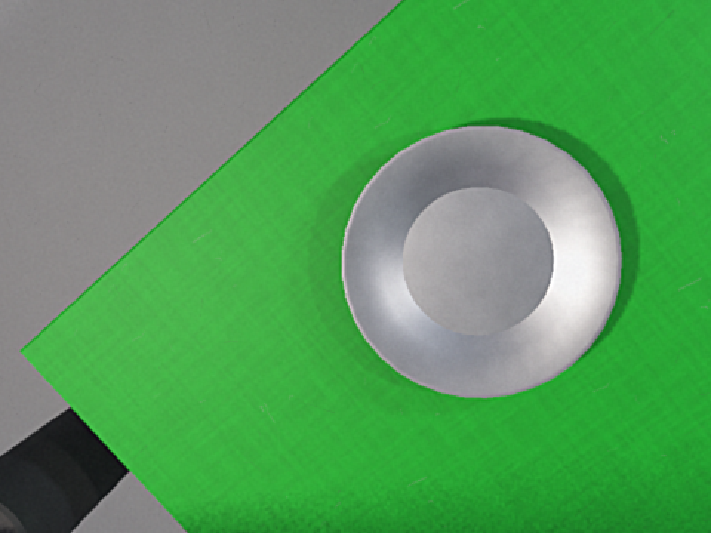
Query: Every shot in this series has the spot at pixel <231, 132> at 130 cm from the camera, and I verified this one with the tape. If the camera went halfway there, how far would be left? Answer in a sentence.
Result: Going by the figure you gave, it's 65 cm.
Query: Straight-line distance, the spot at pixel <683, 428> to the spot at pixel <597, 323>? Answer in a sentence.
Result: I get 10.7 cm.
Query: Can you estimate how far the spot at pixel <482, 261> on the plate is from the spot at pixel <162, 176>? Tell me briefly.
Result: Straight line: 104 cm.
